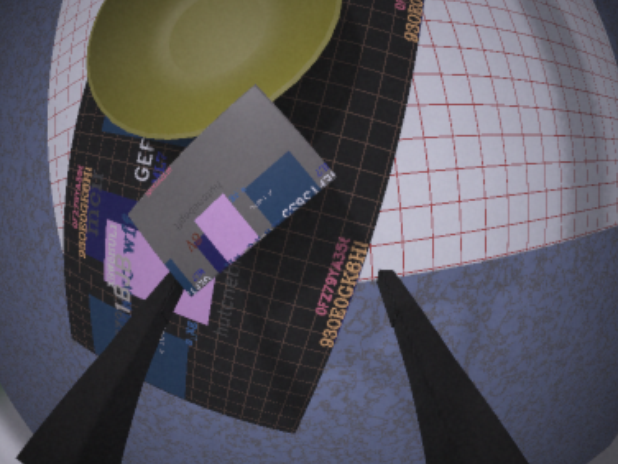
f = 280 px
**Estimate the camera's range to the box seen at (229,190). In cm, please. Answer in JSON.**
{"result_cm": 10.3}

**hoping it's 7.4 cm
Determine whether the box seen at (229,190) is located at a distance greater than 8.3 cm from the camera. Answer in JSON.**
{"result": true}

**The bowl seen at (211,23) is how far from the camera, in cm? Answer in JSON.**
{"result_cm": 15.5}

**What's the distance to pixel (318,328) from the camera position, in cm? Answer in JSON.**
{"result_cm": 20.1}

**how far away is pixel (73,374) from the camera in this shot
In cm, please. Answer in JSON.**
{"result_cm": 128}

